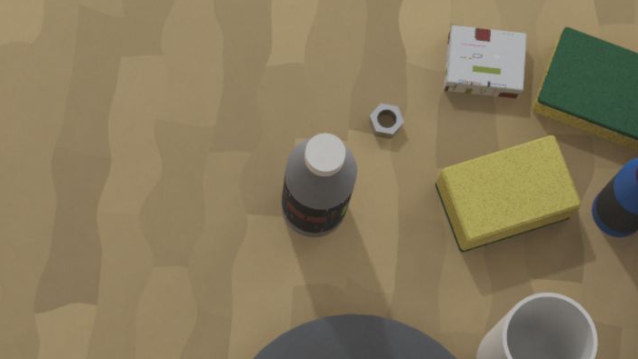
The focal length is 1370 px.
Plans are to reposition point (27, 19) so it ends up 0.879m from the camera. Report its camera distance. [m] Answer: 1.202
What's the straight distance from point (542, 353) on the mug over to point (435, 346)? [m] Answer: 0.092
